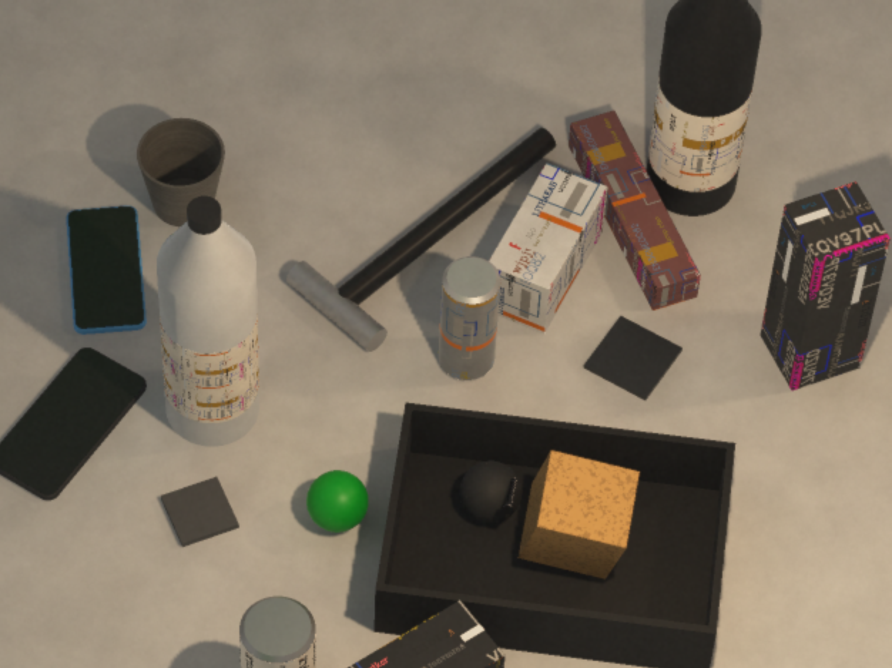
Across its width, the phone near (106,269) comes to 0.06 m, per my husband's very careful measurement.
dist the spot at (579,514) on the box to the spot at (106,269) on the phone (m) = 0.49
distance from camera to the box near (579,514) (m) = 2.74
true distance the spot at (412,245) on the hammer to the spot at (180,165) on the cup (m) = 0.22
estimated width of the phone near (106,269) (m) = 0.06
